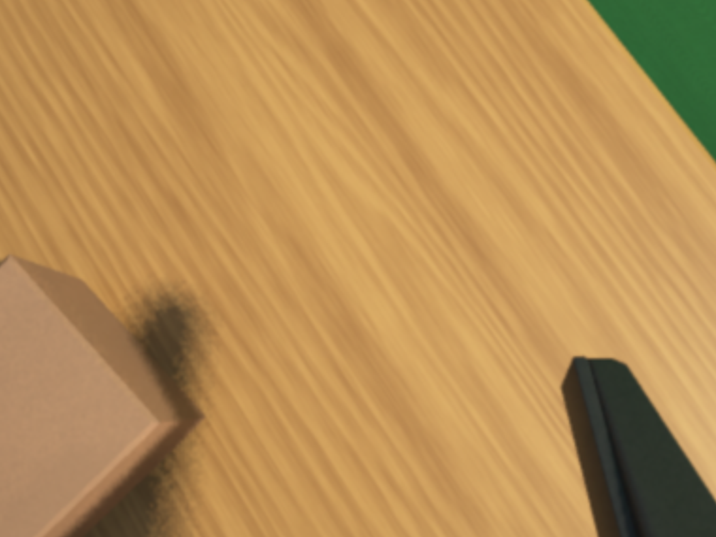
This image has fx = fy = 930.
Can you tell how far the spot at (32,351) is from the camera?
18.5 centimeters
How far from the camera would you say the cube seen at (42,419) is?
18.3 centimeters
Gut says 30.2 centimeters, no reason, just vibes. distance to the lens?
18.3 centimeters
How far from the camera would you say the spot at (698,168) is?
23.3 centimeters
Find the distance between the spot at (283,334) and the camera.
23.1 centimeters
